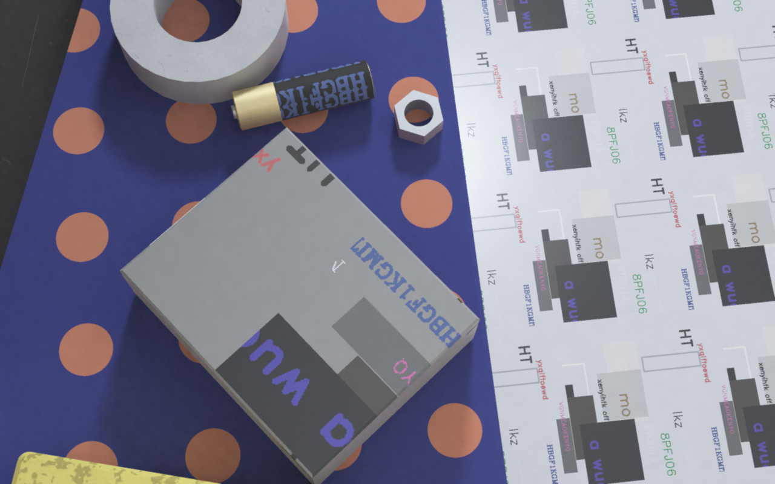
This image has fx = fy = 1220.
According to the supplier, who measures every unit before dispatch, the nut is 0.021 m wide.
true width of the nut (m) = 0.021
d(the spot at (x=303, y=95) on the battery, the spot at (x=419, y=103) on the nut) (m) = 0.054
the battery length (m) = 0.065
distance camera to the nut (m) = 0.561
